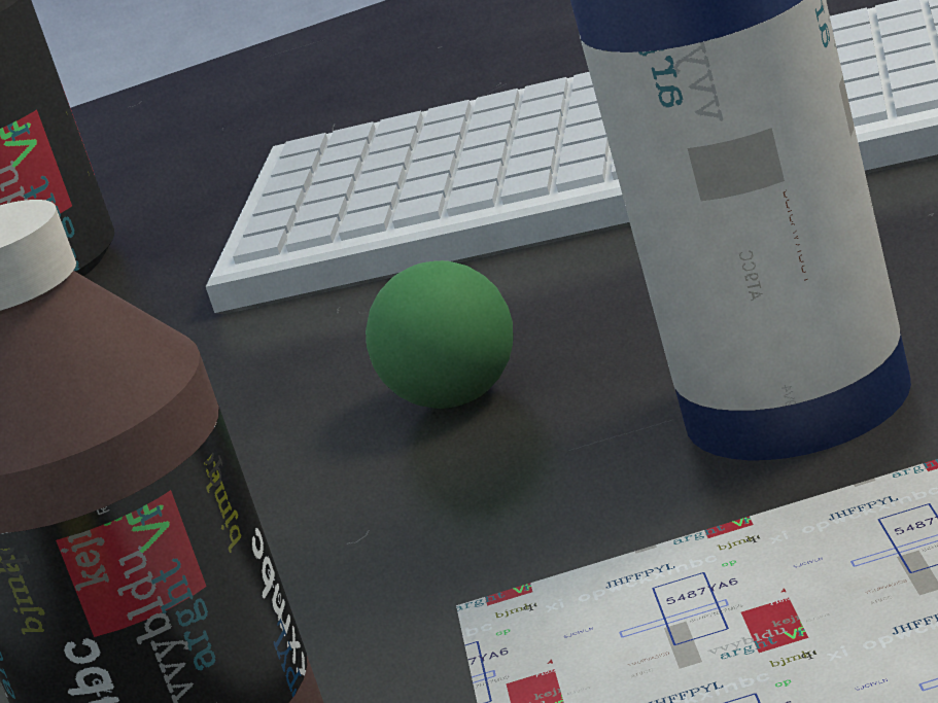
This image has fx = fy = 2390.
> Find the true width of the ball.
42 millimeters
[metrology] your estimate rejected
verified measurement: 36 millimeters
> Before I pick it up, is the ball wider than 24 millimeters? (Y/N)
Y
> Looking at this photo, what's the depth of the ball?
578 millimeters
